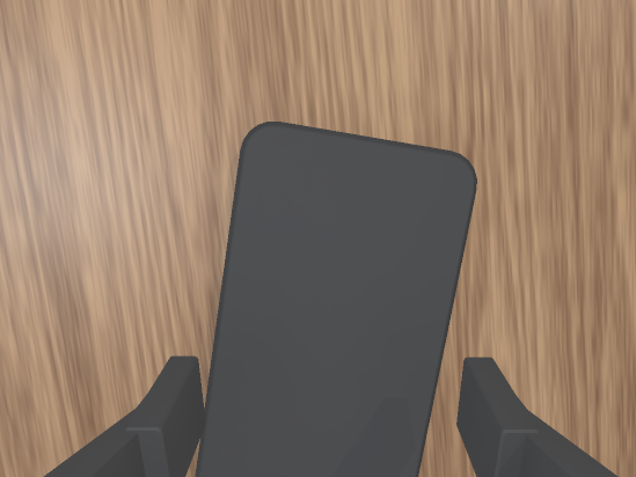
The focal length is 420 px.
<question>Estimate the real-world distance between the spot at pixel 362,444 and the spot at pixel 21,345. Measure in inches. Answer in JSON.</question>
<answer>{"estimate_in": 4.7}</answer>
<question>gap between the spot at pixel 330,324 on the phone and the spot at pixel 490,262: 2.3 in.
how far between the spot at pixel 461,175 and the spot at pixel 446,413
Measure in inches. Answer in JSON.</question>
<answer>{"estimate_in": 3.3}</answer>
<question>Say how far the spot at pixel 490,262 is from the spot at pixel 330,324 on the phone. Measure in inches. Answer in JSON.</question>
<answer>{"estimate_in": 2.3}</answer>
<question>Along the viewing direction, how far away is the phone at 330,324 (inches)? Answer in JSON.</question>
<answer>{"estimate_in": 5.4}</answer>
